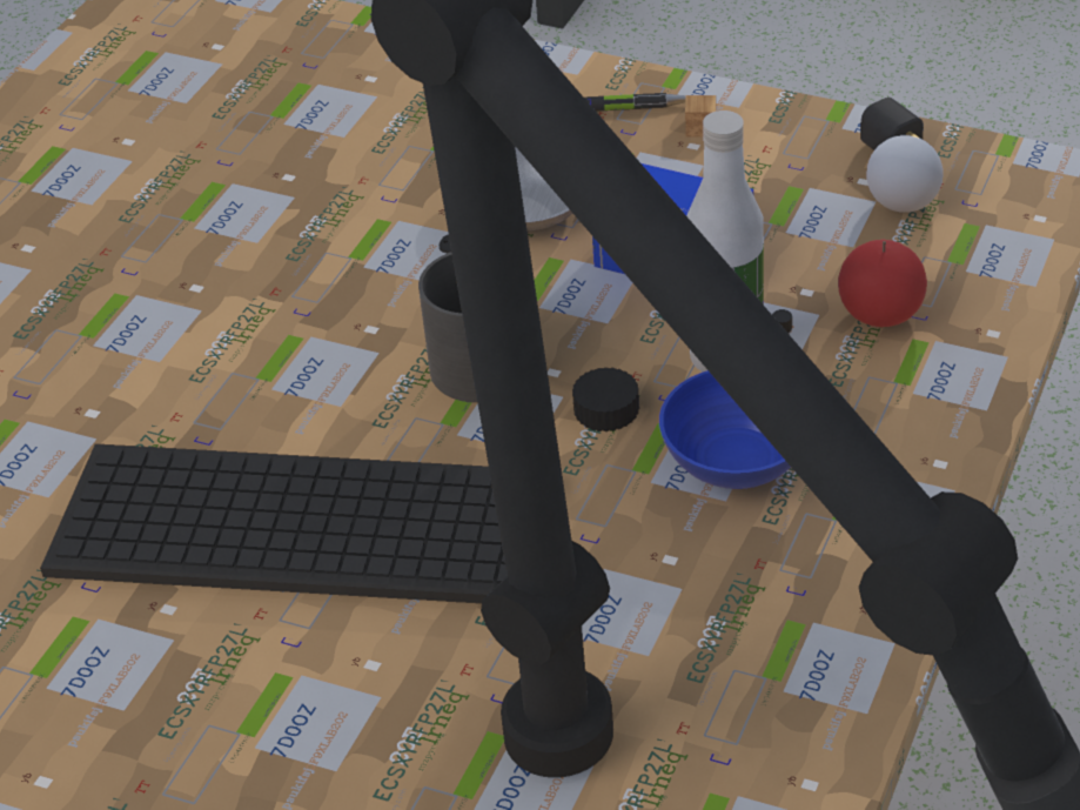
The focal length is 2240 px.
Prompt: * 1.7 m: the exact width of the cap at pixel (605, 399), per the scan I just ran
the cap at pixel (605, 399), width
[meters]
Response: Roughly 0.05 m. The 1.7 m figure must have the wrong number or unit.

